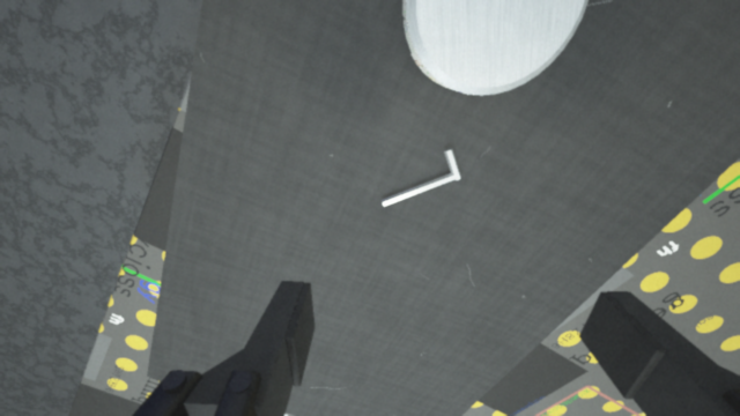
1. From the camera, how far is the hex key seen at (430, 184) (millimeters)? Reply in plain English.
The z-distance from the camera to the hex key seen at (430, 184) is 205 millimeters.
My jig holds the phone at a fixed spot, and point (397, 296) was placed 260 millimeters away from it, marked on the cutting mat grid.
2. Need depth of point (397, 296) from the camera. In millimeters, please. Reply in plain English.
The range from the camera to point (397, 296) is 260 millimeters.
